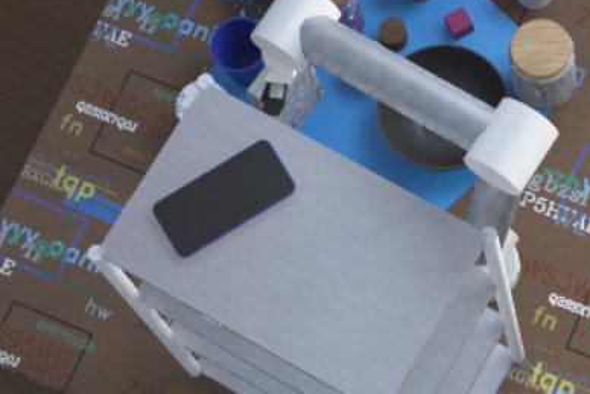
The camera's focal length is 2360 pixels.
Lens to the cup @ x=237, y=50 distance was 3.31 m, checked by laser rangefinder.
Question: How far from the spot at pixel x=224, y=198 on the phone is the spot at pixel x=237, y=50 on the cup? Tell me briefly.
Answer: Straight line: 0.72 m.

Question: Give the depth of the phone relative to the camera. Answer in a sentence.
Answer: The depth is 2.61 m.

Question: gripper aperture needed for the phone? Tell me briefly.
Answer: 0.07 m

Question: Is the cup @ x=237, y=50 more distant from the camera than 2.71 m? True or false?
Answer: true

